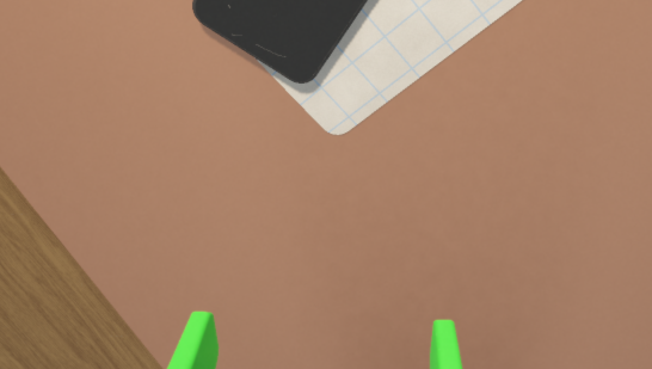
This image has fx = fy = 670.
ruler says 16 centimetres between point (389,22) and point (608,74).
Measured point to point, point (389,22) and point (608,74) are 16 centimetres apart.
